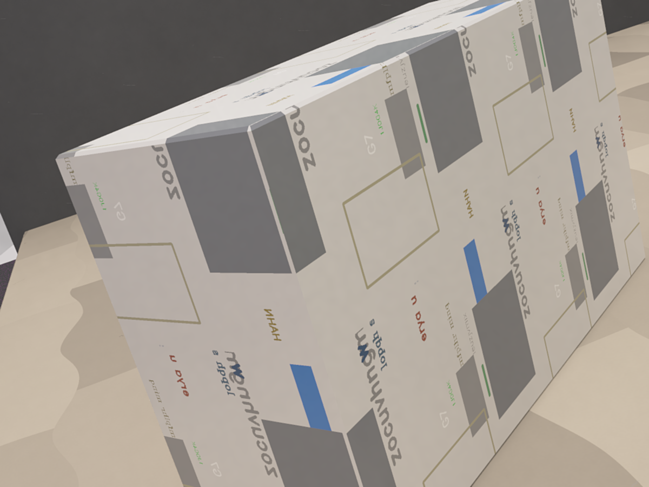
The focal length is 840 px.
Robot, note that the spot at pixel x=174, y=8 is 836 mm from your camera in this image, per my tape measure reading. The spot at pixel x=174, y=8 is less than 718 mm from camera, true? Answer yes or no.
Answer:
no
